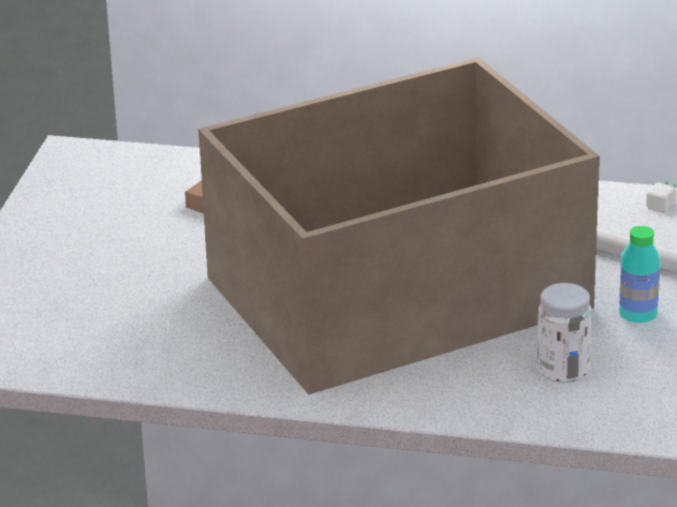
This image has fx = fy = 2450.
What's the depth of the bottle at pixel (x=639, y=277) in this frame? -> Roughly 9.9 ft
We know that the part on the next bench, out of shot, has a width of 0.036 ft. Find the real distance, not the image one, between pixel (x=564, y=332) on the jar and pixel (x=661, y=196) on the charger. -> Roughly 1.4 ft
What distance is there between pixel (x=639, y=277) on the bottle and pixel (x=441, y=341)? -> Roughly 0.8 ft
